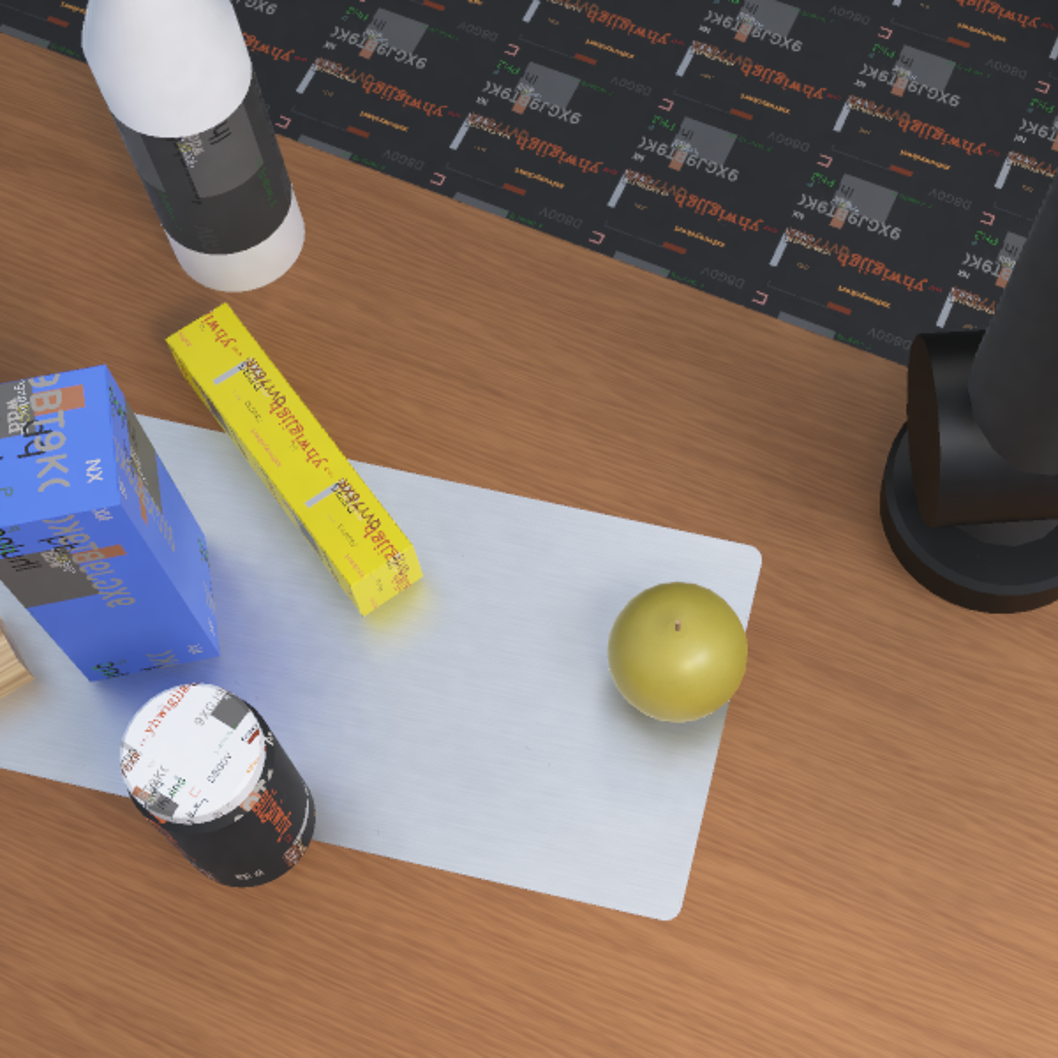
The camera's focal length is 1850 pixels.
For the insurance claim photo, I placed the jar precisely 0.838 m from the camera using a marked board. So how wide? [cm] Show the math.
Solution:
Depth = 83.8 cm (as stated)
Edge pixels: (166, 838), (272, 732)
Size in the image = sqrt((272 - 166)**2 + (838 - 732)**2) = 150 px
Real size = depth * size in the image / focal length = 83.8 * 150 / 1850 = 6.8 cm
